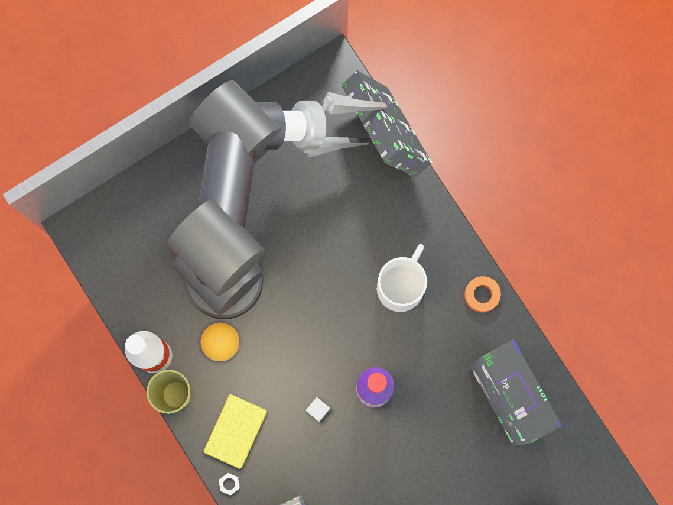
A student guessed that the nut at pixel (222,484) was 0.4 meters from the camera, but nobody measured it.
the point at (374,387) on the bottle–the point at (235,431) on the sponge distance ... 0.3 meters
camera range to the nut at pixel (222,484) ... 2.3 meters
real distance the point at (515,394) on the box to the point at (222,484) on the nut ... 0.5 meters
